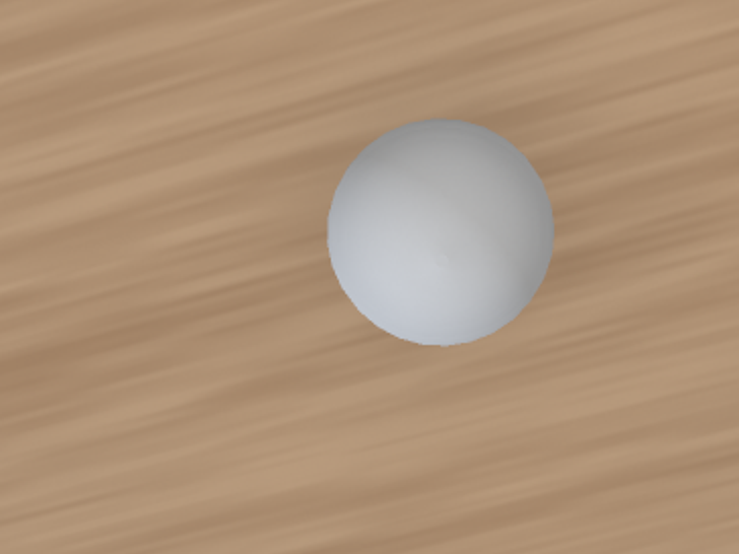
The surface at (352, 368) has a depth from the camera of 9 inches.
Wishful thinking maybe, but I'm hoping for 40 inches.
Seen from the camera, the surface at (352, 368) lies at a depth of 9 inches.
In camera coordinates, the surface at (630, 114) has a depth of 8 inches.
